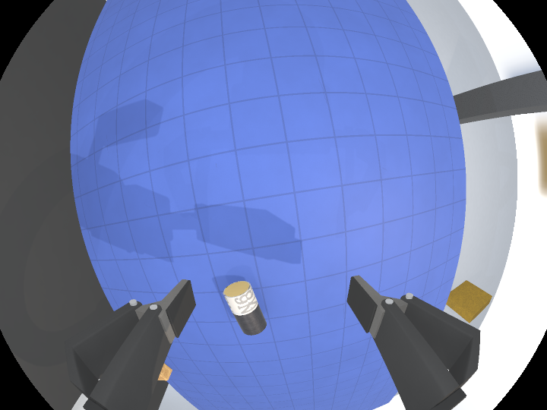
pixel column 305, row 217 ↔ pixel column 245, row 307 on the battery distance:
4 inches.
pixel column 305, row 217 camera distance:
6 inches.
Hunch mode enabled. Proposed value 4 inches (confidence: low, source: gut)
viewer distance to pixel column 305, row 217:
6 inches.
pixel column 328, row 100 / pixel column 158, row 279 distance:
10 inches.
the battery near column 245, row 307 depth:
6 inches.
